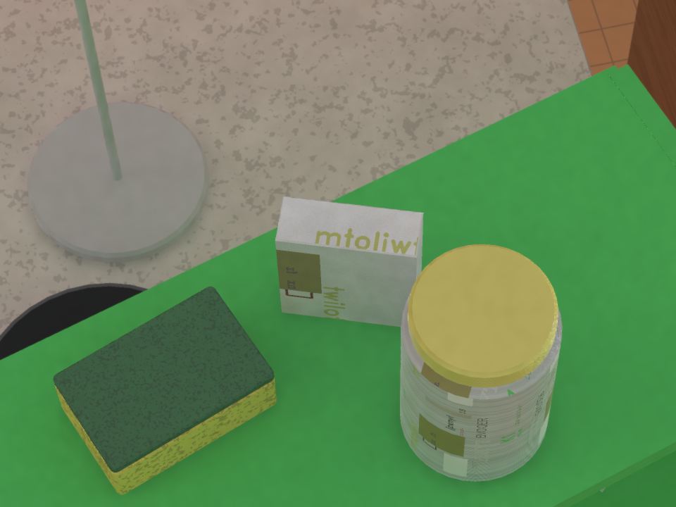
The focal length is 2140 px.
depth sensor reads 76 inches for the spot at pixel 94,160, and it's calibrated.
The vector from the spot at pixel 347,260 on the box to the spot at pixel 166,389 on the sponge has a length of 4.9 inches.
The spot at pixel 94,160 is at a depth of 76 inches.
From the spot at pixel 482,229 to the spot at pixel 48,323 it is 24.1 inches.
